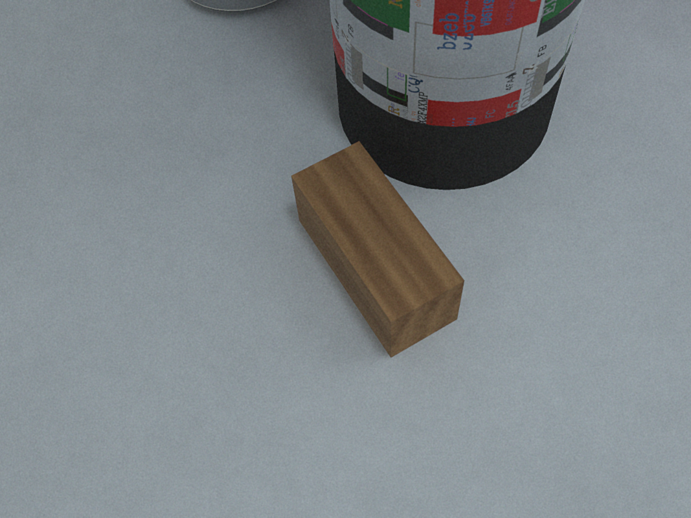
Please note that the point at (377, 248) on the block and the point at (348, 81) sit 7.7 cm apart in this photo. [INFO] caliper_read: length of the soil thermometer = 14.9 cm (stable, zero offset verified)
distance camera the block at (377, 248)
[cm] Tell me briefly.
30.8 cm.
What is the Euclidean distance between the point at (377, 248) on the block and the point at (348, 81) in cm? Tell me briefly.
I get 7.7 cm.
